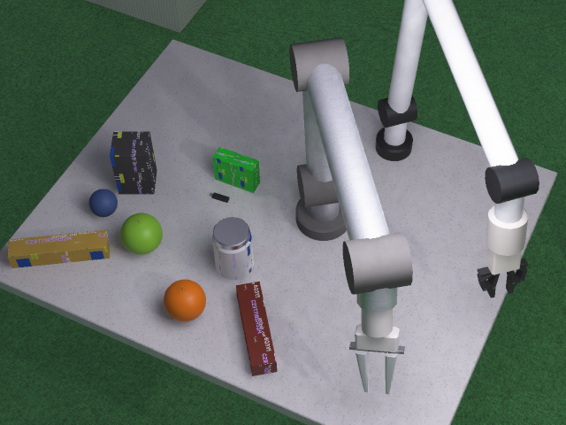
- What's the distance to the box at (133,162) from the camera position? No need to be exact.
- Roughly 2 m from the viewpoint.
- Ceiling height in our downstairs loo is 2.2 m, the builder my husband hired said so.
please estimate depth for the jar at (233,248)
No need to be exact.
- Close to 1.8 m.
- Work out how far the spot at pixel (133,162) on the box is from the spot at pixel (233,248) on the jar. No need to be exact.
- approx 0.3 m
